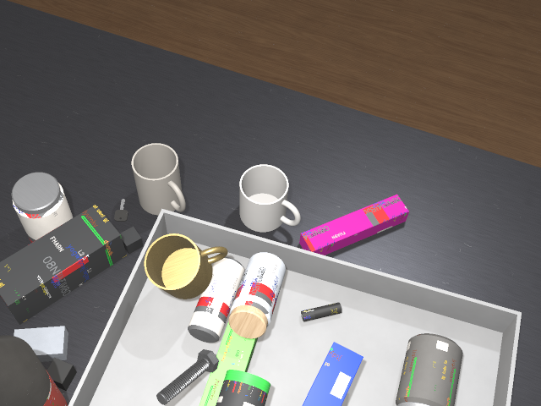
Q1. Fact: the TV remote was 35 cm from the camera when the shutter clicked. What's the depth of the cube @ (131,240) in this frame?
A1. 119.4 cm

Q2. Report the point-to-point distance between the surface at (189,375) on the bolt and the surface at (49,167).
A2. 51.6 cm

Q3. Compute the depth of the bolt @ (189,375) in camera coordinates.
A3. 102.4 cm

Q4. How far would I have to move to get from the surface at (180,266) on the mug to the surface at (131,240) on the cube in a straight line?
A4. 11.2 cm

